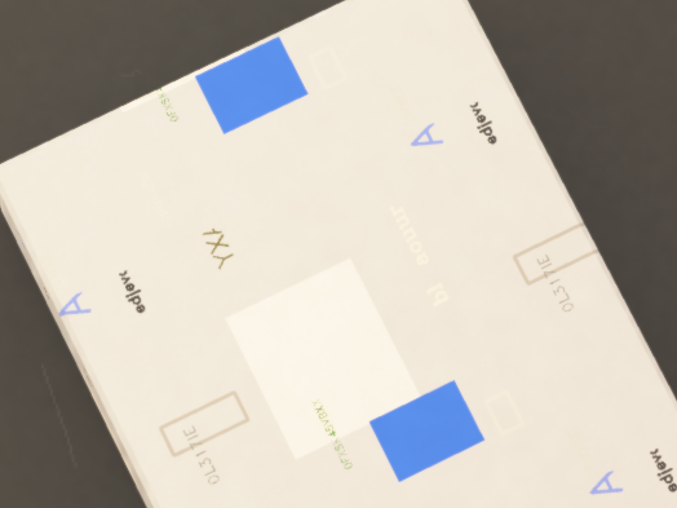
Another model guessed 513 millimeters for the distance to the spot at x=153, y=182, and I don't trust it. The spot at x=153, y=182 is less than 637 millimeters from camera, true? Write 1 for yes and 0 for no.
1
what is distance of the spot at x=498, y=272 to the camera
435 millimeters
